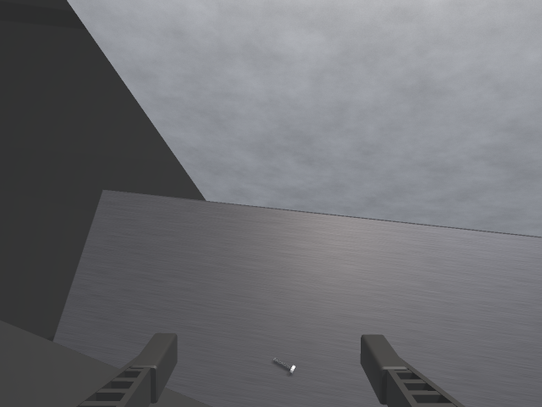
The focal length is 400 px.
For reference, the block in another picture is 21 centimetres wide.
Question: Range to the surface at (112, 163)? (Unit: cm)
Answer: 148.8

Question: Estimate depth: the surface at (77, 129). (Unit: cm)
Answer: 156.4

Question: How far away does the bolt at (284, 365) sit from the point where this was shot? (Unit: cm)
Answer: 38.5

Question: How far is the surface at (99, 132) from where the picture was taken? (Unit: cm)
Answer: 154.6

